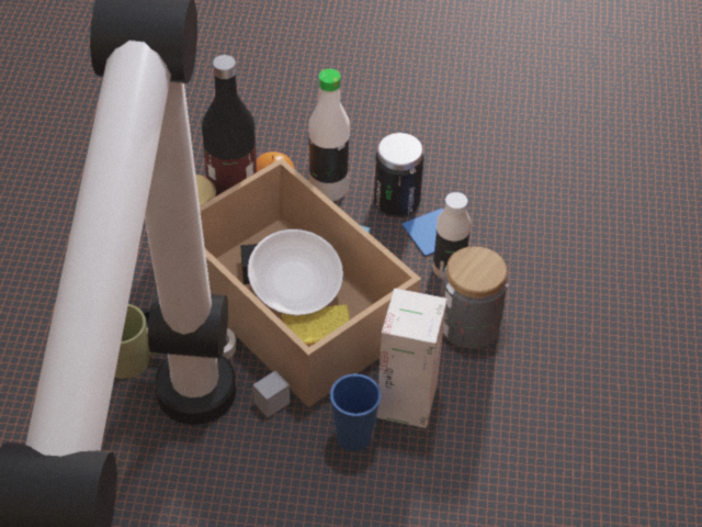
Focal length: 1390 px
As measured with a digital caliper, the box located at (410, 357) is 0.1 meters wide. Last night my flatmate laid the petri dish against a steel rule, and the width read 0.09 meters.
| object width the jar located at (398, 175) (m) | 0.09 |
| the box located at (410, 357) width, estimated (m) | 0.1 |
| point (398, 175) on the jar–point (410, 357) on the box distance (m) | 0.49 |
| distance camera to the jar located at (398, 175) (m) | 2.68 |
